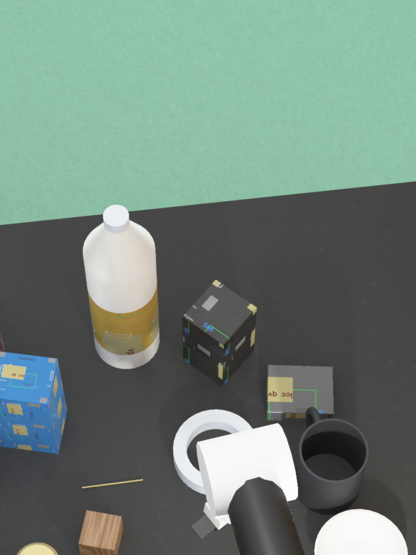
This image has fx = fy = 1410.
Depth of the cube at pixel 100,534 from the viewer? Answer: Depth: 1.73 meters.
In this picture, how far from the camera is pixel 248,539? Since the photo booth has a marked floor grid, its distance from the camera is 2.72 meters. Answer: The depth is 2.72 meters.
